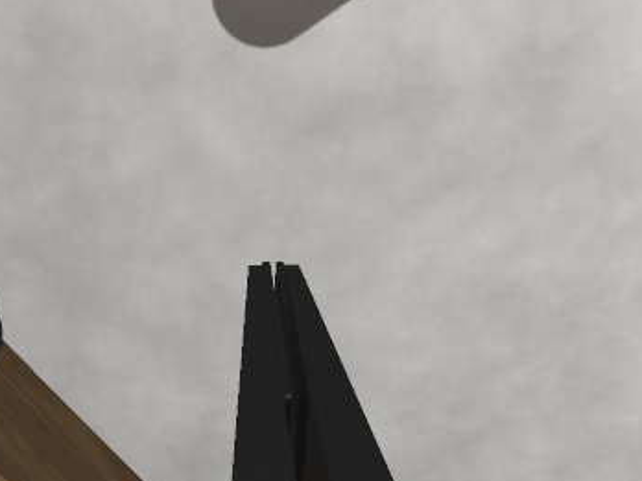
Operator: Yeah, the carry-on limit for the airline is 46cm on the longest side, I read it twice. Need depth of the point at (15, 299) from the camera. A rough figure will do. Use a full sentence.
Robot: The distance from the camera to the point at (15, 299) is 46cm.
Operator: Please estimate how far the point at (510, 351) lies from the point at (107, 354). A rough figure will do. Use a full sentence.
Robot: From the point at (510, 351) to the point at (107, 354) it is 26cm.
